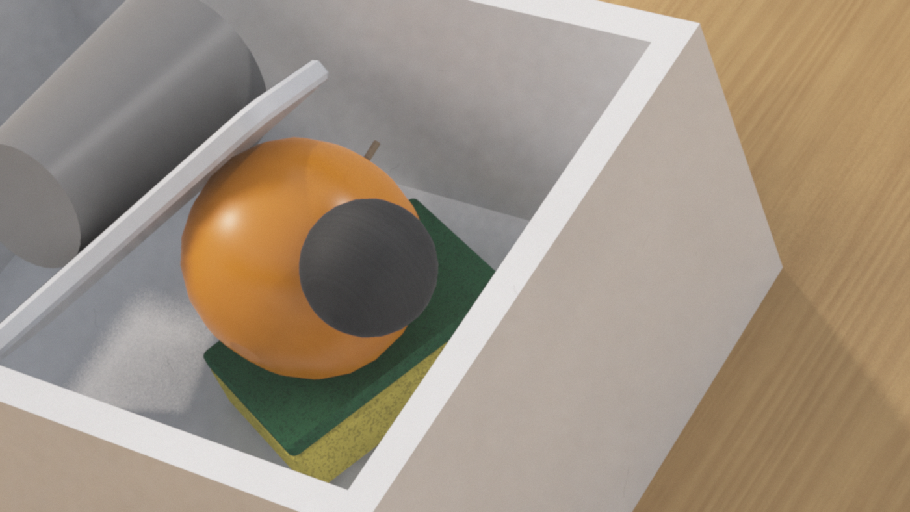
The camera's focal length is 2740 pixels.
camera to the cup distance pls 35.4 in
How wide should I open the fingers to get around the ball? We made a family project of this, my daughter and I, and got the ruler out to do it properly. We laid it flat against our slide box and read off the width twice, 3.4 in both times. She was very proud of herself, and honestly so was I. 1.7 in
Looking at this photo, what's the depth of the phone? 34.4 in
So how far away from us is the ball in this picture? 32.3 in
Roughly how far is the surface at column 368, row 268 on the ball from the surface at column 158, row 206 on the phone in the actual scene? 3.5 in
